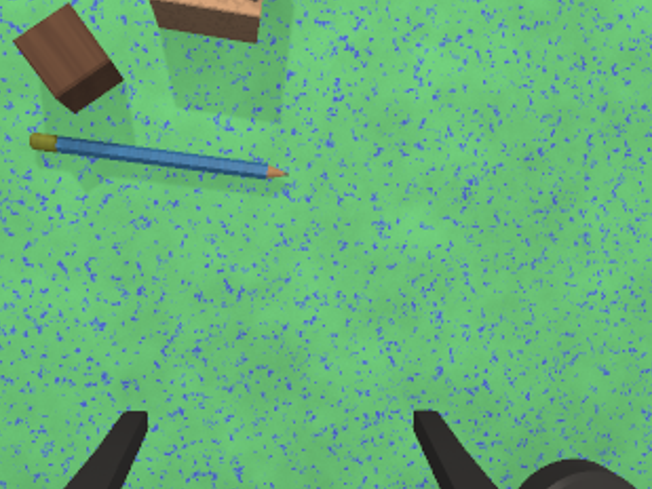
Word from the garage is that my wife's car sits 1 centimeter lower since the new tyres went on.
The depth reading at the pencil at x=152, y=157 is 26.8 centimeters.
